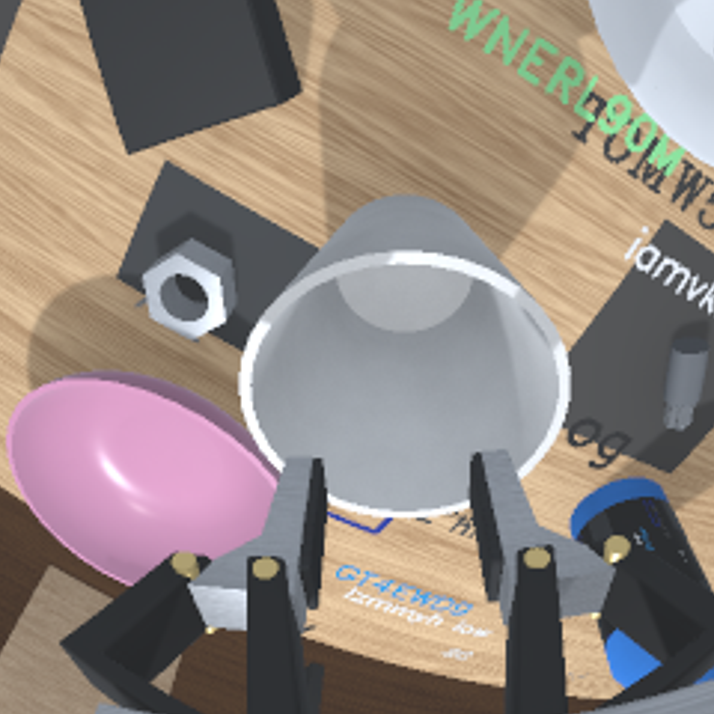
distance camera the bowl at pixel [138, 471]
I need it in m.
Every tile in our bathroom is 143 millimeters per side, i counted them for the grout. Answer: 0.29
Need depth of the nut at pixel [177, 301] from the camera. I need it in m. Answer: 0.231
